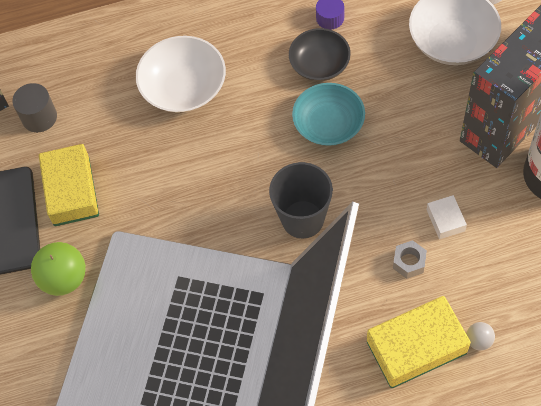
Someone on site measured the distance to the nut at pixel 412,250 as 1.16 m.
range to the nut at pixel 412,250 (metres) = 1.16
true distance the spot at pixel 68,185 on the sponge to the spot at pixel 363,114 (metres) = 0.34
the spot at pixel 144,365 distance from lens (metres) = 1.12
